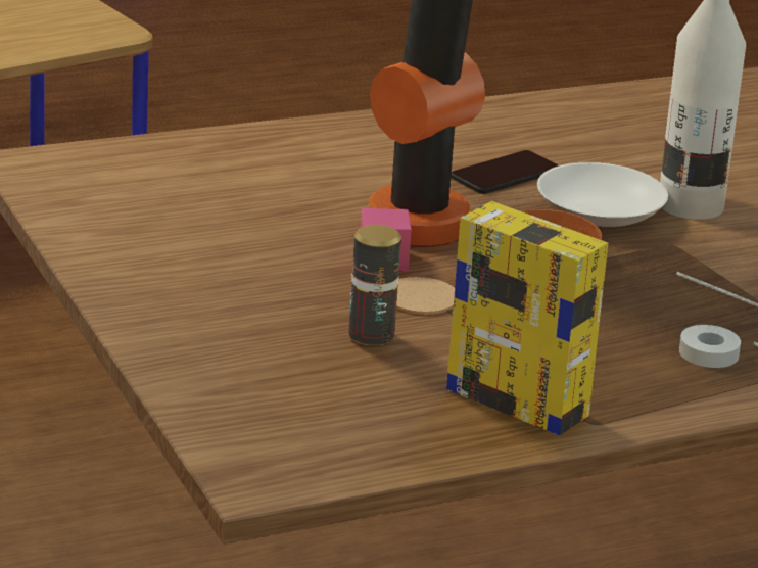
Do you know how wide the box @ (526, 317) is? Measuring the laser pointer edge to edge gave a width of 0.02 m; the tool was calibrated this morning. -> About 0.16 m
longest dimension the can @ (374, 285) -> About 0.14 m
